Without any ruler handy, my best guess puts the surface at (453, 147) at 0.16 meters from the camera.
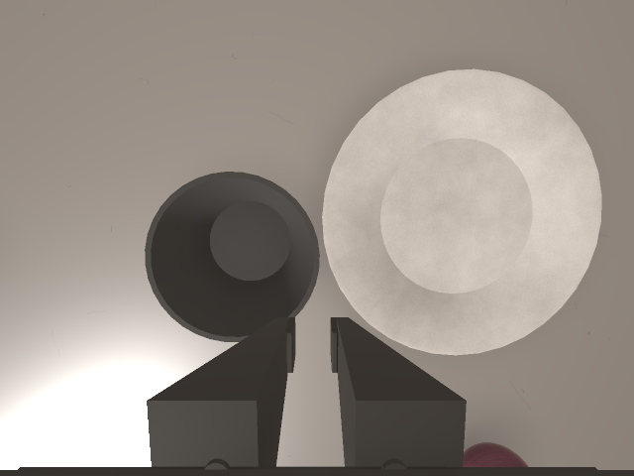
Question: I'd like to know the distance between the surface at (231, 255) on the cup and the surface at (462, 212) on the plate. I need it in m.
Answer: 0.17

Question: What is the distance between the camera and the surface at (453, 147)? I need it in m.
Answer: 0.263

